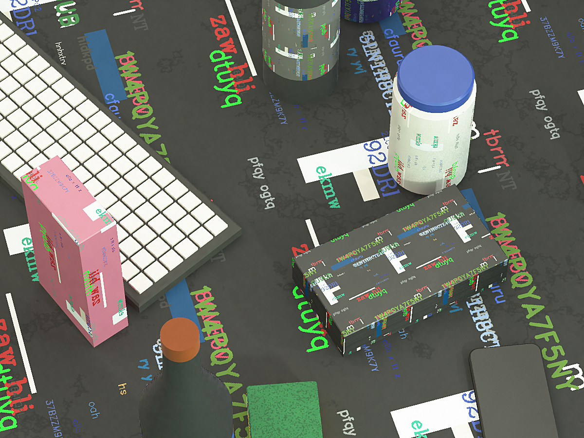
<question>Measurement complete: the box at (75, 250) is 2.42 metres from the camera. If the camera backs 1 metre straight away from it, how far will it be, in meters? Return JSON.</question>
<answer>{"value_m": 3.42}</answer>
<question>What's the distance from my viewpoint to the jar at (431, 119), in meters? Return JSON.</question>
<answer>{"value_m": 2.58}</answer>
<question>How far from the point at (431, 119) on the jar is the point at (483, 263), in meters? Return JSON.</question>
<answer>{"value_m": 0.19}</answer>
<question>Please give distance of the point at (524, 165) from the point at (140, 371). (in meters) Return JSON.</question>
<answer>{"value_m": 0.58}</answer>
